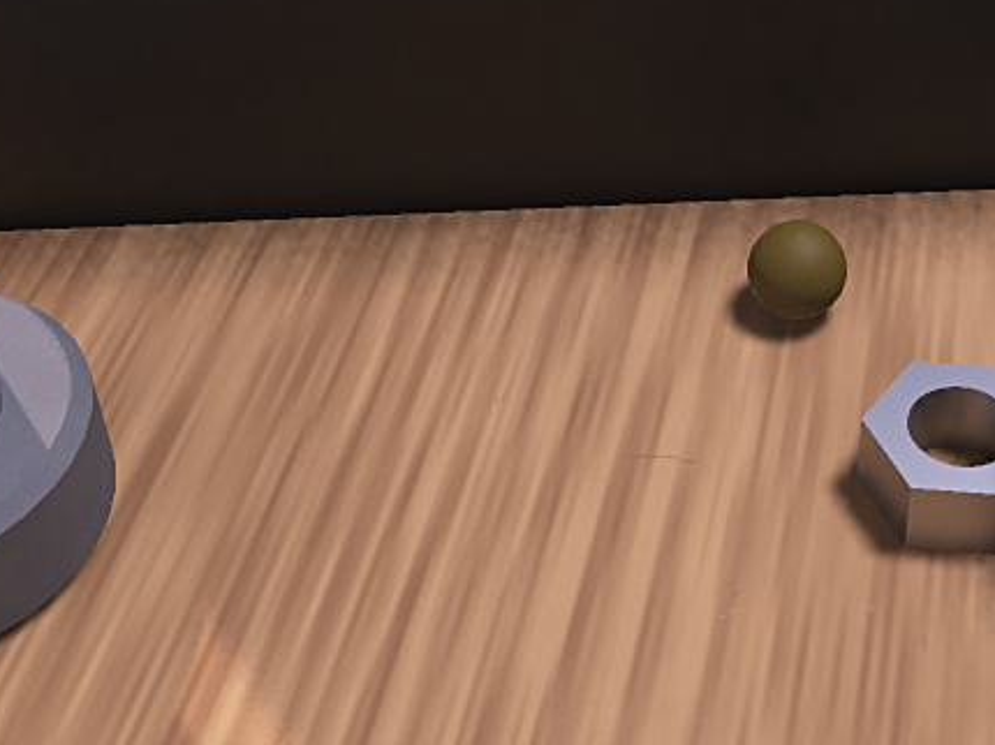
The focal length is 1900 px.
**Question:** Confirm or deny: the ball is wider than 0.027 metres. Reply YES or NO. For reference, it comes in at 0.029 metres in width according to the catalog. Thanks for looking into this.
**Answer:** YES

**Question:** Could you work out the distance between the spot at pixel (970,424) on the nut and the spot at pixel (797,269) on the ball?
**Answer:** 0.069 metres

